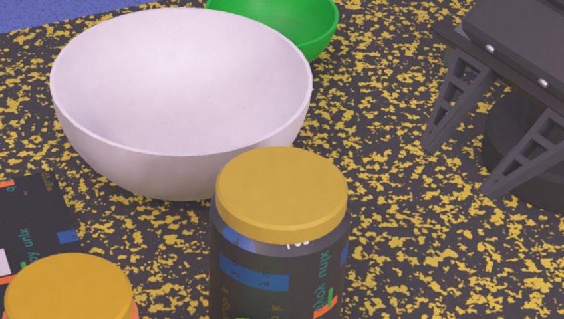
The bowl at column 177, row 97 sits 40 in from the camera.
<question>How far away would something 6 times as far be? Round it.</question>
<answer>240 in</answer>
